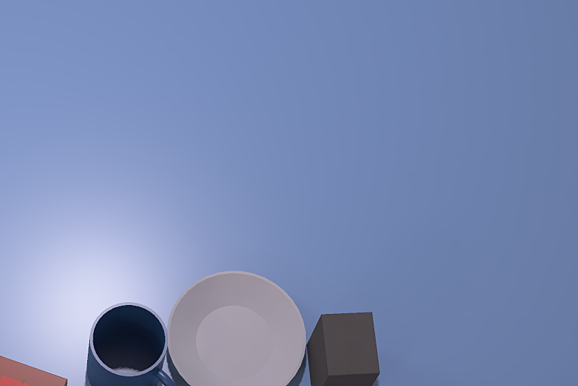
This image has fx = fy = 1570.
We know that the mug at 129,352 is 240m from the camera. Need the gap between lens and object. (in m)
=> It looks closer to 1.68m, so I'd double-check that 240m.
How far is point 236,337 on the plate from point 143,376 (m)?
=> 0.15m.
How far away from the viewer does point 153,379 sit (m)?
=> 1.62m.
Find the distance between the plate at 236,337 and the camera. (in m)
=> 1.7m.
